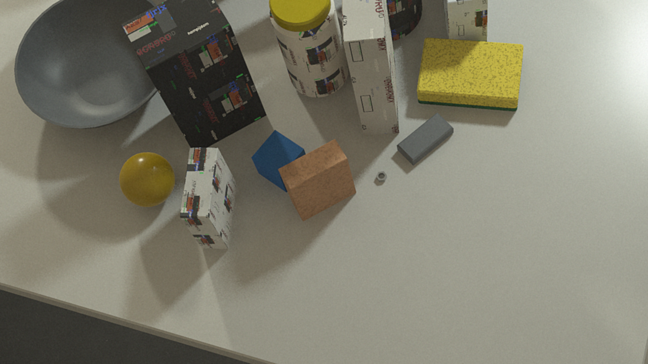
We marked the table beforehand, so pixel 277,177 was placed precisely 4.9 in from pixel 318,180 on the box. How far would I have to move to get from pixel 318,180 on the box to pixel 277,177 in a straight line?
4.9 in.
